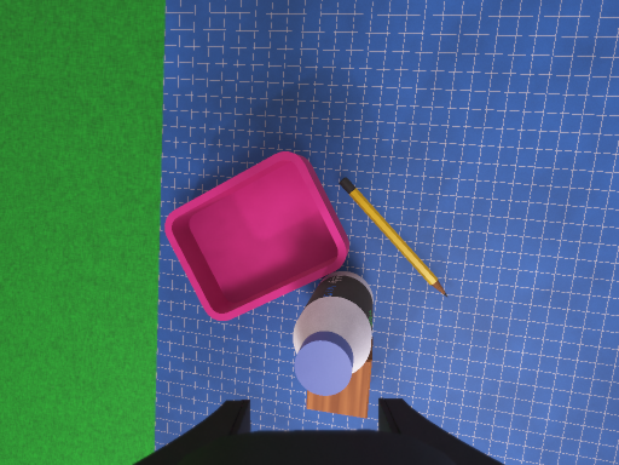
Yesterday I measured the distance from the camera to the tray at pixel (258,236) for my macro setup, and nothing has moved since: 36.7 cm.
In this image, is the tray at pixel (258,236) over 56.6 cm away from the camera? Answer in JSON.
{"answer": false}

